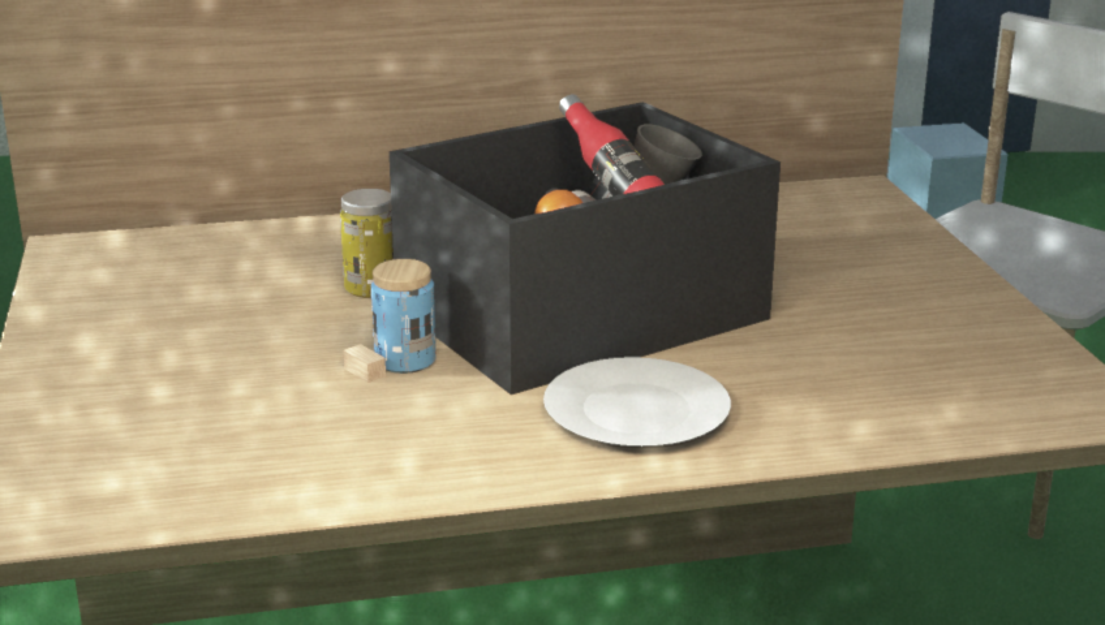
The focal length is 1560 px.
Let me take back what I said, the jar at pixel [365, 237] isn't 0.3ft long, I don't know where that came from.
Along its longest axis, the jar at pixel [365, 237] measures 0.5ft.
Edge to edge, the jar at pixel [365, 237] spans 0.2ft.
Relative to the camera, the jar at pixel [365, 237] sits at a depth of 6.8ft.
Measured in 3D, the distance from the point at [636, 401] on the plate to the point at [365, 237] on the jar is 1.5ft.
